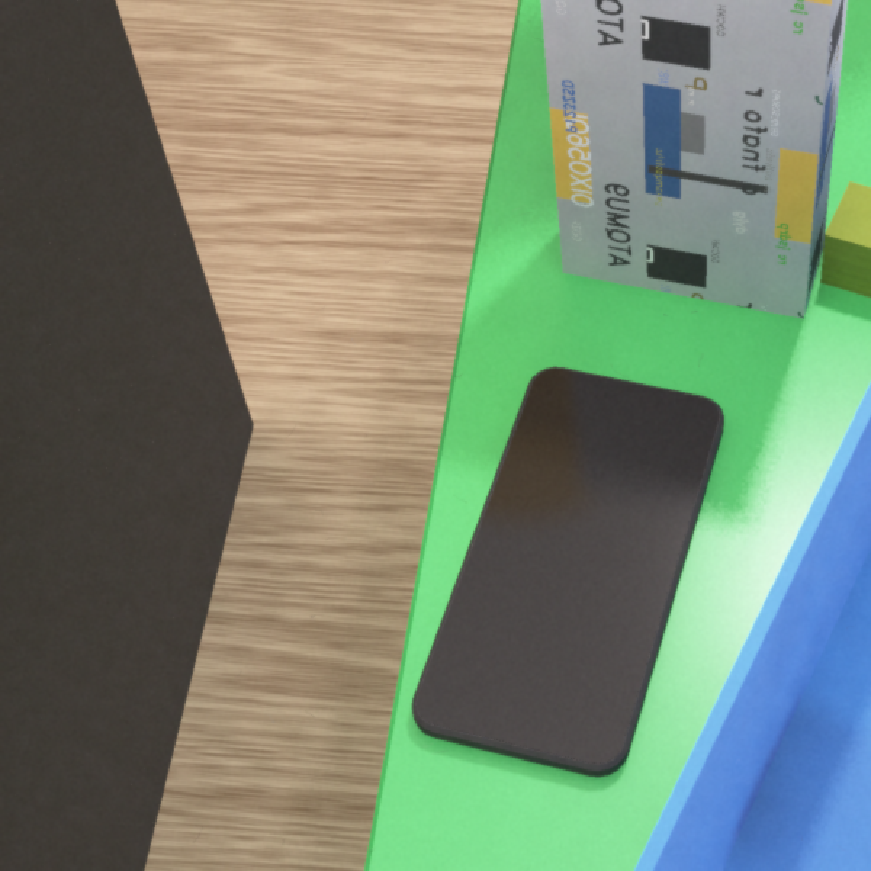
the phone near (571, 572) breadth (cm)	7.6
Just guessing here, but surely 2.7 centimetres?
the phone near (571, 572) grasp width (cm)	7.6
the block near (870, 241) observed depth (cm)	72.5
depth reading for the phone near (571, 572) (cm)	67.2
